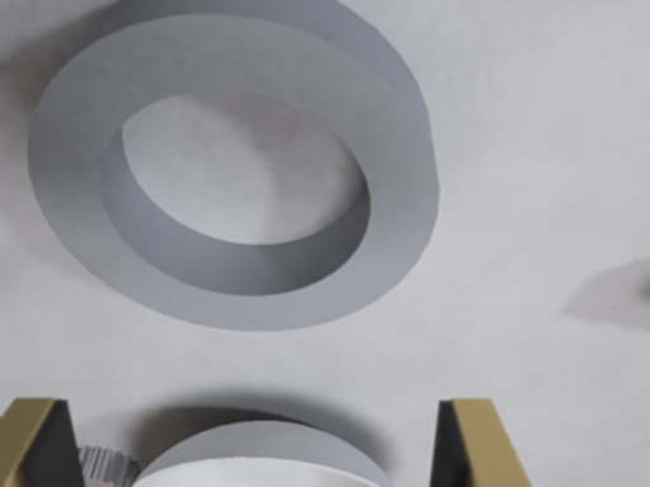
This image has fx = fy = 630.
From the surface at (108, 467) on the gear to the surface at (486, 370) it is 20 cm.
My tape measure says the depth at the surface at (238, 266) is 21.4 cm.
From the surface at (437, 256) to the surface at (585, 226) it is 5 cm.
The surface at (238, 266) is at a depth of 21.4 cm.
